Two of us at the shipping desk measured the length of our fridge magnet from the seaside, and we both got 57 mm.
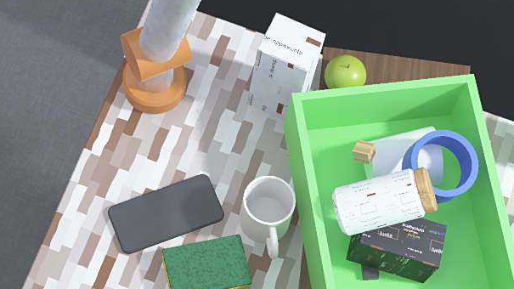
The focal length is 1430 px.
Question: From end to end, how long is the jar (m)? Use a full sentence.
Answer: The true length of the jar, not its pixel size, is 0.13 m.

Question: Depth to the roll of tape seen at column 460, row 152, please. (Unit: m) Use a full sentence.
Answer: The roll of tape seen at column 460, row 152 has a depth from the camera of 1.99 m.

